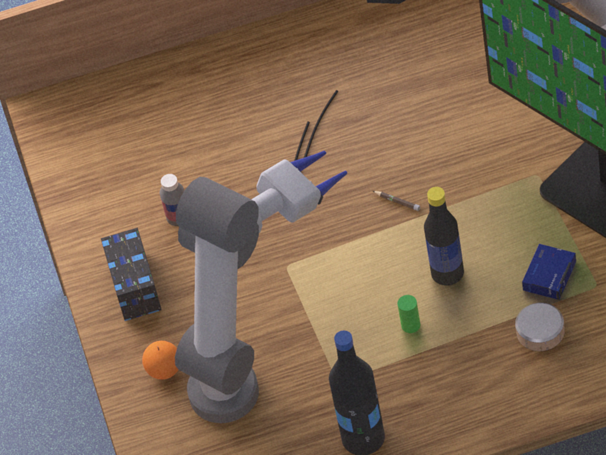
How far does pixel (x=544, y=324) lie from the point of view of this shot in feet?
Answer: 16.7 feet
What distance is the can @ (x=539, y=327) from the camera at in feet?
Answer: 16.7 feet
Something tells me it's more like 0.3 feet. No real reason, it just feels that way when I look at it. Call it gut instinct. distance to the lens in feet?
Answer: 16.7 feet
